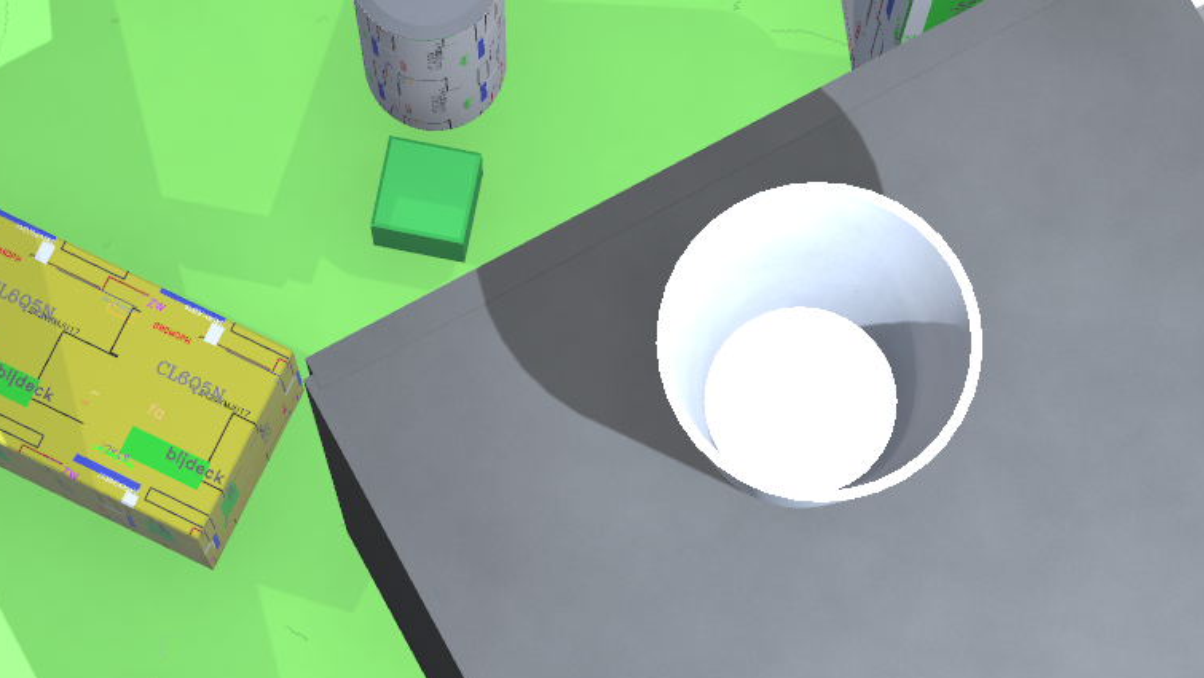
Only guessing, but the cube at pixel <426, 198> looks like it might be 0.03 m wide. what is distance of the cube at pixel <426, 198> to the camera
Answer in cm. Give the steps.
Real size ≈ 3.5 cm
Edge pixels: (379, 189), (474, 208)
Size in pixels = √((474 − 379)² + (208 − 189)²) = 97 px
Focal length ≈ 4330 px
Distance = focal length × real size / size in pixels = 4330 × 3.5 / 97 = 156.2 cm
